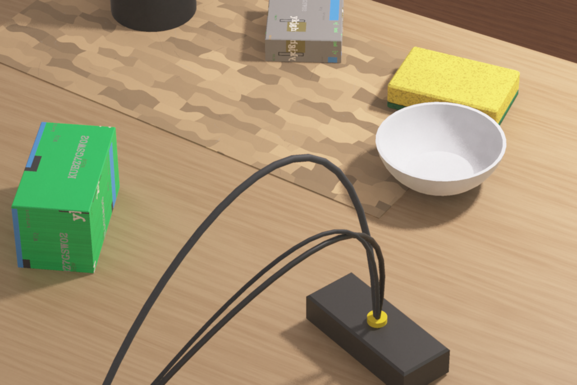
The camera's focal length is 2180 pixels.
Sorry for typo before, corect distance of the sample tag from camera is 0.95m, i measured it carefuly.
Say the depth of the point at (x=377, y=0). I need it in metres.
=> about 3.67 m
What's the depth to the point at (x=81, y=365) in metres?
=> about 1.82 m
